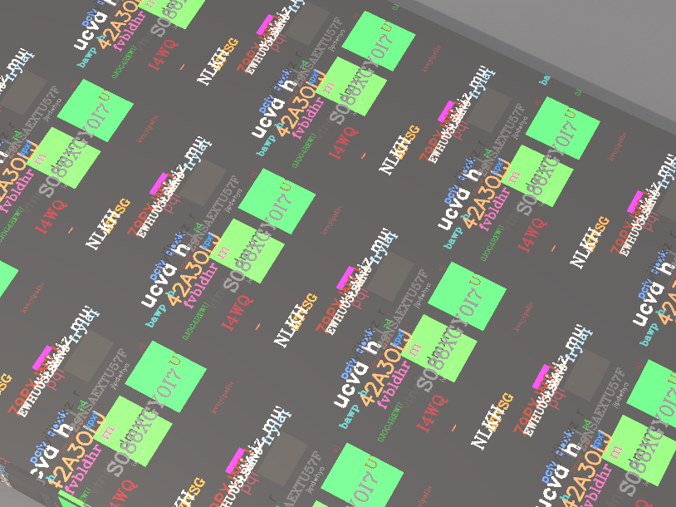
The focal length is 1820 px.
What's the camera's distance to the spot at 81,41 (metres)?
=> 0.516
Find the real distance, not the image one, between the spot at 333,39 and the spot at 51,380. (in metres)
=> 0.127
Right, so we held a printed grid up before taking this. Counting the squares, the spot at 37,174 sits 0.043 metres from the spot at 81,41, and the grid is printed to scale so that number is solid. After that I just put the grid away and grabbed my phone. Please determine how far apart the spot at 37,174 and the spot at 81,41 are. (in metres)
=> 0.043
